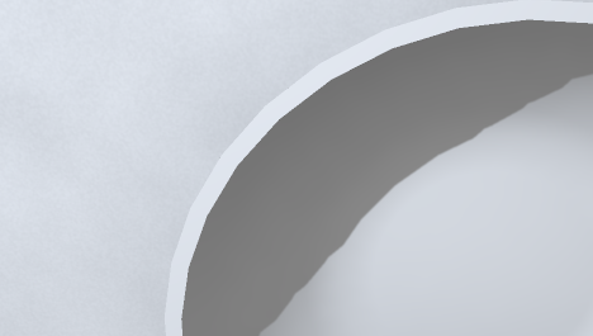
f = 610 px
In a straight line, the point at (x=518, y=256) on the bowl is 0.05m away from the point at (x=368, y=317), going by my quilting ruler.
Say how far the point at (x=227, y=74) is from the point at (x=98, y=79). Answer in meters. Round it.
About 0.04m
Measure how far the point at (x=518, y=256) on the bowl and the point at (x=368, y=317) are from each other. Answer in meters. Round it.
0.05m
